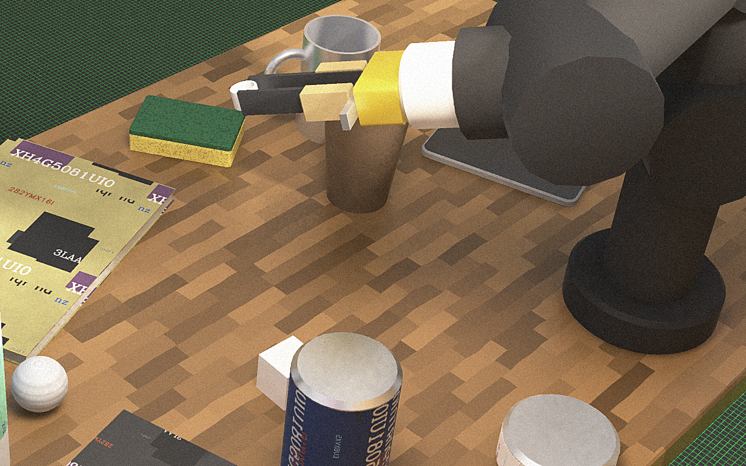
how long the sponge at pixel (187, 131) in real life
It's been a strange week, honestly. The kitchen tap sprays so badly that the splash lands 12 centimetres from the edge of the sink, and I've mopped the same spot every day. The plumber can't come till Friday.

9.8 centimetres

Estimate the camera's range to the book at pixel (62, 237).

115.6 centimetres

